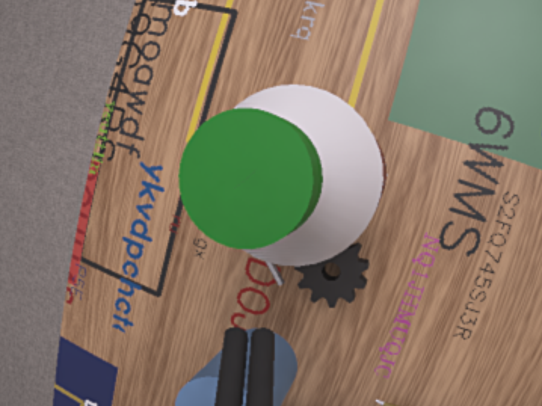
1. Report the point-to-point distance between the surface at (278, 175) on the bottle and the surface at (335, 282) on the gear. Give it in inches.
Roughly 5.8 inches.
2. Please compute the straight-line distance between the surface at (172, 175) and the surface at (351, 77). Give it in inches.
I get 4.5 inches.
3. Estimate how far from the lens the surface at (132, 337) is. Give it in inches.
About 10.9 inches from the camera.
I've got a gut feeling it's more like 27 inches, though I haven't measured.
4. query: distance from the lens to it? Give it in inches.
Around 10.9 inches.
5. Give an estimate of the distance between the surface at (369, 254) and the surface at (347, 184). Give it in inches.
That's roughly 4.9 inches.
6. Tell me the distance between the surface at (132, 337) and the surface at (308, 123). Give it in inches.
That's roughly 8.5 inches.
